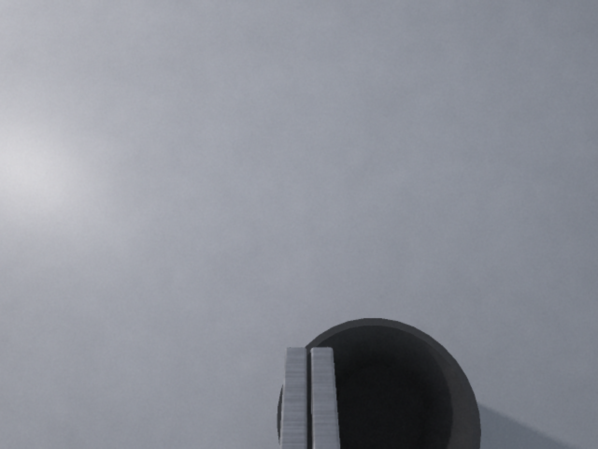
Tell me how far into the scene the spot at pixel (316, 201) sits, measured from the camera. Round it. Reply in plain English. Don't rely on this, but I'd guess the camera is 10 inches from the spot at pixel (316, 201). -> Relative to the camera, the spot at pixel (316, 201) sits at a depth of 13 inches.
